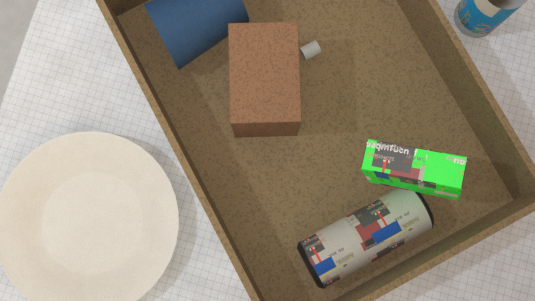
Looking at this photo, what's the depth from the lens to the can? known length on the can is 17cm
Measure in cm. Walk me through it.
Actual size = 17.0 cm (as stated)
Opposite edges: (306, 267), (426, 202)
Apparent size = sqrt((426 - 306)**2 + (267 - 202)**2) = 136 px
Focal length ~ 590 px
Depth = focal length * actual size / apparent size = 590 * 17.0 / 136 = 73.8 cm
